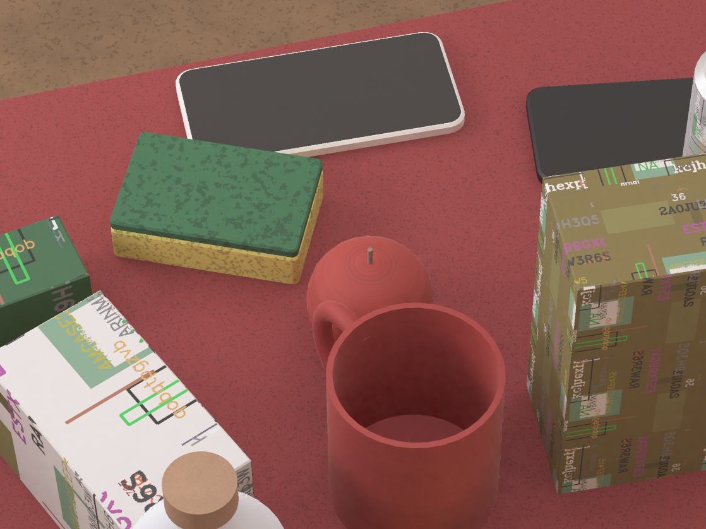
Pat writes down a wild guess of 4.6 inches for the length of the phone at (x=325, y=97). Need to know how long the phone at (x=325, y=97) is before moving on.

5.8 inches

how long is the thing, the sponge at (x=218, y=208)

4 inches

